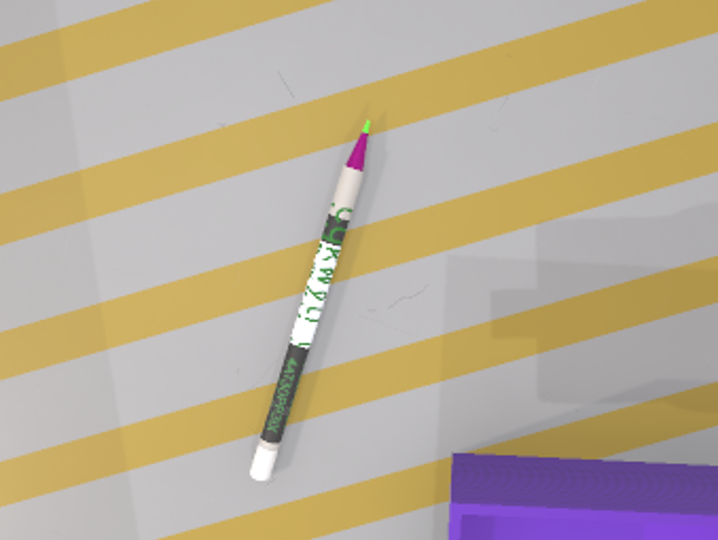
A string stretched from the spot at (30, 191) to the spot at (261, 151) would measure 8.6 centimetres.
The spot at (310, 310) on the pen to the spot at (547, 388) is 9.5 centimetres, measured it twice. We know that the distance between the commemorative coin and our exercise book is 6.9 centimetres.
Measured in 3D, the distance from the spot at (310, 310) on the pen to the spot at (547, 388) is 9.5 centimetres.
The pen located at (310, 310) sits 32.9 centimetres from the camera.
